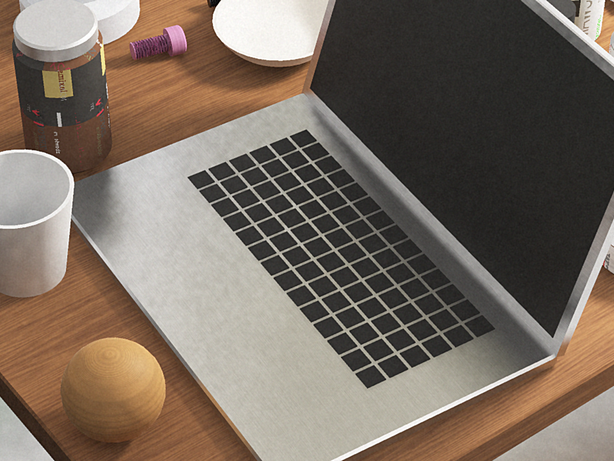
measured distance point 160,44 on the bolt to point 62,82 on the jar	0.2 m
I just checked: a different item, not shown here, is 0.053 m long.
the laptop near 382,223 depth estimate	1.5 m
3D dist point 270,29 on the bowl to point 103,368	0.5 m
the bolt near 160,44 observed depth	1.6 m
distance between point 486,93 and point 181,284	0.3 m
